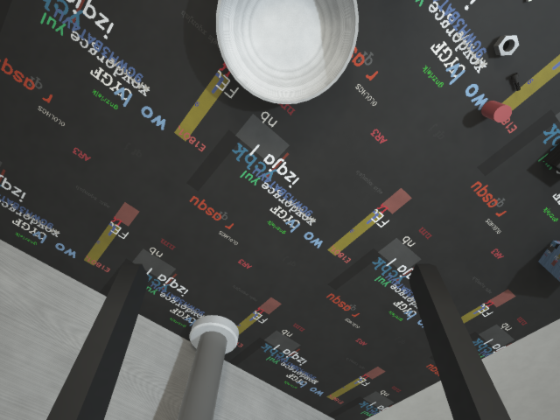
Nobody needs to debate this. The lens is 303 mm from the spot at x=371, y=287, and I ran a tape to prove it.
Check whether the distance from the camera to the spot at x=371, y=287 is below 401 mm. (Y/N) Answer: Y
